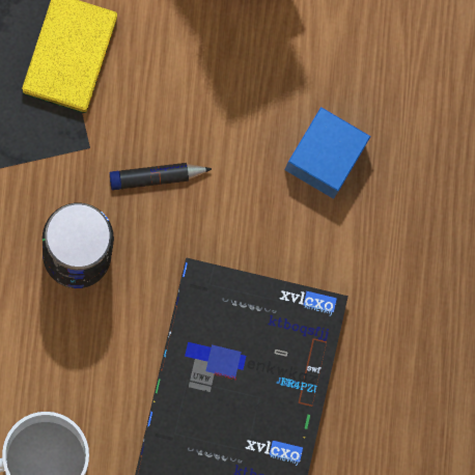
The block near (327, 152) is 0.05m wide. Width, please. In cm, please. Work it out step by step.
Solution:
True size ≈ 5.0 cm (your figure)
No estimate is needed, so the answer is 5.0 cm.
